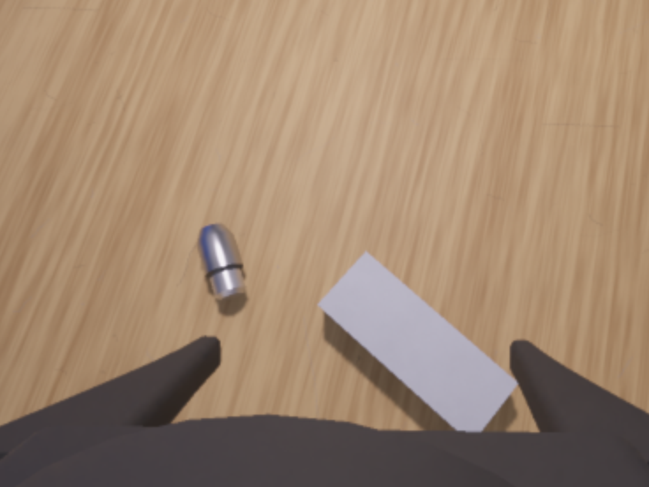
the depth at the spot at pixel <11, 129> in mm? 334 mm
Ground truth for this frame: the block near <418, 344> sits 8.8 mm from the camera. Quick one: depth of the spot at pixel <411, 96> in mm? 311 mm
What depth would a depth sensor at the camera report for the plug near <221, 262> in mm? 282 mm
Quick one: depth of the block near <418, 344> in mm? It looks closer to 256 mm, so I'd double-check that 8.8 mm.
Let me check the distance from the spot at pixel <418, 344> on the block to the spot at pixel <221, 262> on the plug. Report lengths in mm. 106 mm
